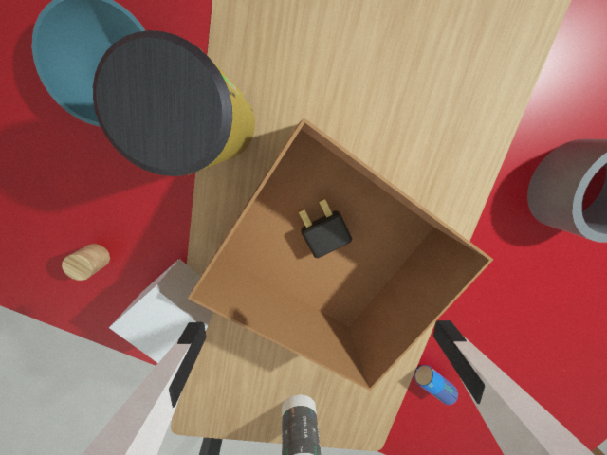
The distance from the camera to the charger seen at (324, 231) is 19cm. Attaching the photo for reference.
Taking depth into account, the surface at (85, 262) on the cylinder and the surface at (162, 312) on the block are 6.4cm apart.
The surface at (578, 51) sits 18cm from the camera.
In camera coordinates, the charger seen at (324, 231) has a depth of 19cm.
